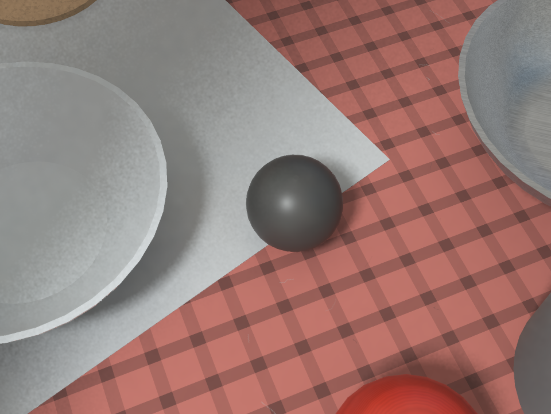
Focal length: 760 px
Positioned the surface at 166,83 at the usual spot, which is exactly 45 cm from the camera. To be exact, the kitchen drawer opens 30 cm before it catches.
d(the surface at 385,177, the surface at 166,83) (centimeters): 14.1
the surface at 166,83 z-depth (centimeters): 45
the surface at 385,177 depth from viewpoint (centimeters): 41.9
